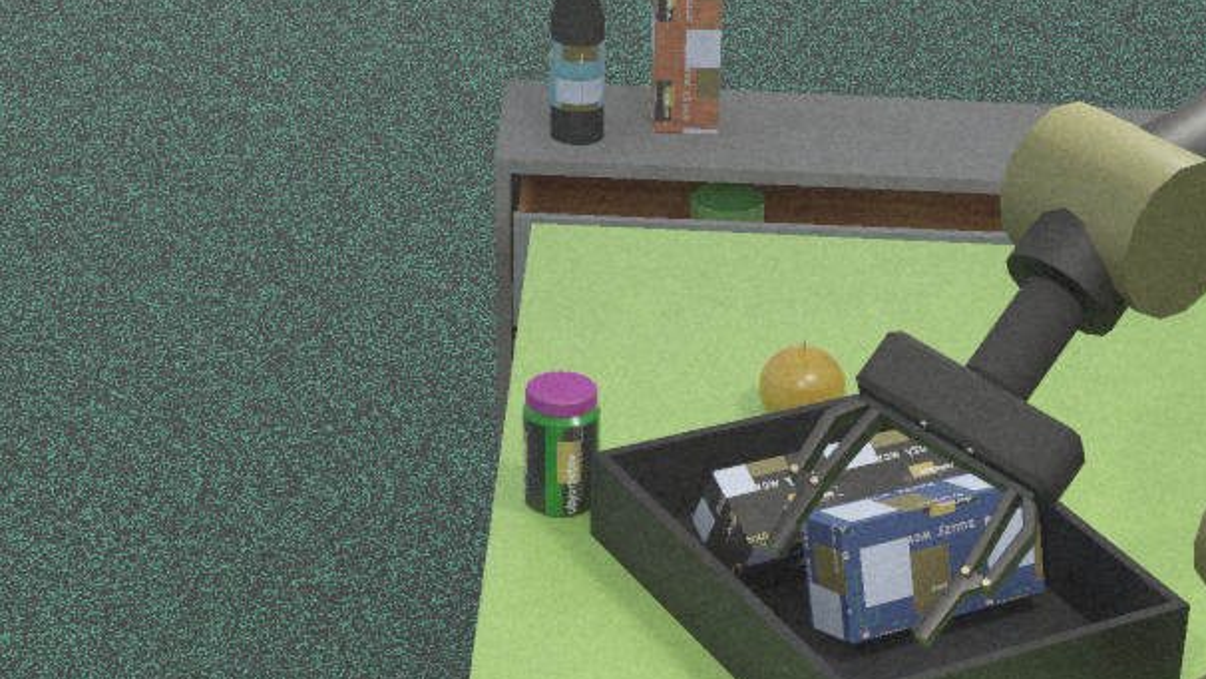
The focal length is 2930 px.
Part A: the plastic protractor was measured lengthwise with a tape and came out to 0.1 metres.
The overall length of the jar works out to 0.12 metres.
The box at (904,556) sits 2.24 metres from the camera.
